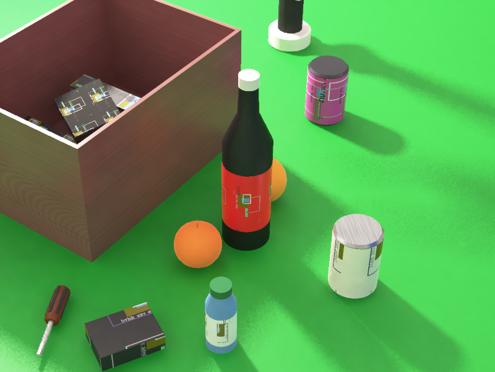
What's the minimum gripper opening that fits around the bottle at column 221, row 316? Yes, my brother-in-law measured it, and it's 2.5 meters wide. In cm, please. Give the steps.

2.5 meters can't be right, so I'll go by the picture.
Depth ≈ 124.6 cm
Edges: (205, 315), (236, 315)
Size in pixels = 236 - 205 = 31 px
Focal length ≈ 920 px
Real size = depth × size in pixels / focal length = 124.6 × 31 / 920 = 4.2 cm
